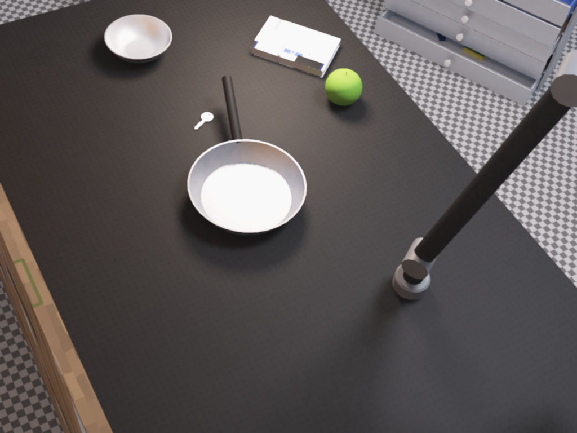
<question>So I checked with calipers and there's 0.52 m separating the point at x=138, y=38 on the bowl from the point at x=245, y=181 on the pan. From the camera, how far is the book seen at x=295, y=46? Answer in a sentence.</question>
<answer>The book seen at x=295, y=46 has a depth from the camera of 1.95 m.</answer>
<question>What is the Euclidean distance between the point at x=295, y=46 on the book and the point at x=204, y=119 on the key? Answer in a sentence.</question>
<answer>Between the point at x=295, y=46 on the book and the point at x=204, y=119 on the key, the distance is 0.33 m.</answer>
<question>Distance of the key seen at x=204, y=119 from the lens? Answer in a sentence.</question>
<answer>The distance between the lens and the key seen at x=204, y=119 is 1.8 m.</answer>
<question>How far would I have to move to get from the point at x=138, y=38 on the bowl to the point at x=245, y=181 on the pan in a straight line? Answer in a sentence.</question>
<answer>In the real scene, the point at x=138, y=38 on the bowl and the point at x=245, y=181 on the pan are separated by 0.52 m, point to point.</answer>
